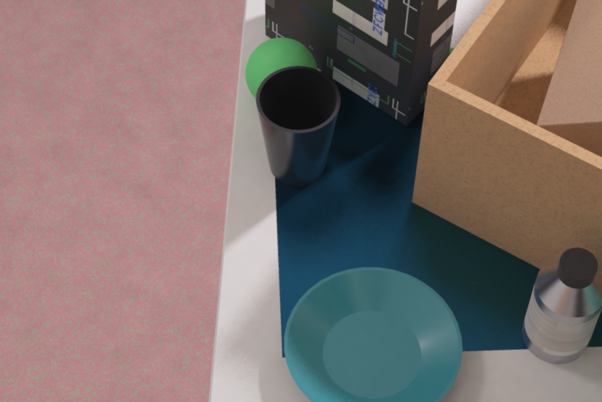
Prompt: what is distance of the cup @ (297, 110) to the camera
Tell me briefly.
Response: Roughly 129.5 centimeters from the viewpoint.

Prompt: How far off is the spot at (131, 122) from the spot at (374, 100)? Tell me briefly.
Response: roughly 122.6 centimeters

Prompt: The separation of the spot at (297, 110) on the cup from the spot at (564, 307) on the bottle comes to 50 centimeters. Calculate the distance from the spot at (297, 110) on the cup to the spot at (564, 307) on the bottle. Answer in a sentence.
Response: I get 50 centimeters.

